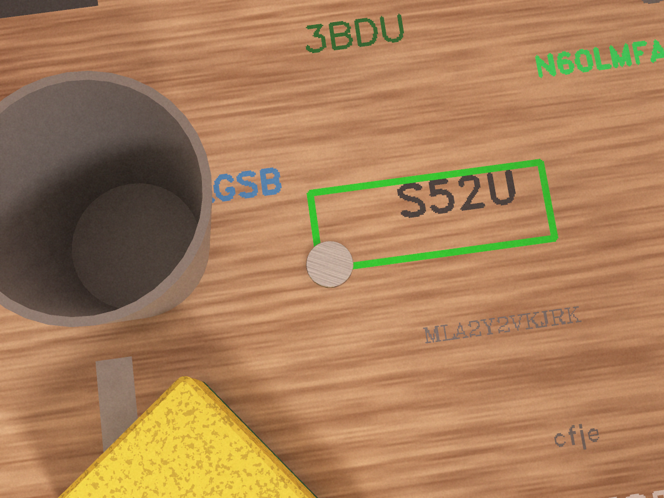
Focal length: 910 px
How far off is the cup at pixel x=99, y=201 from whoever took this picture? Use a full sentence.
The depth of the cup at pixel x=99, y=201 is 0.36 meters.
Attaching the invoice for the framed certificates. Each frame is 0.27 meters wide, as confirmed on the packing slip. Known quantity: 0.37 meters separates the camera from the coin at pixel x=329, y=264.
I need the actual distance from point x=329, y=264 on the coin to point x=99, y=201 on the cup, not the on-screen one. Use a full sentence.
Measured point to point, point x=329, y=264 on the coin and point x=99, y=201 on the cup are 0.1 meters apart.
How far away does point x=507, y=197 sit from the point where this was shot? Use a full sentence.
Point x=507, y=197 sits 0.38 meters from the camera.
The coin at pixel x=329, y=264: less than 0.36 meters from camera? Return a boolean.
False
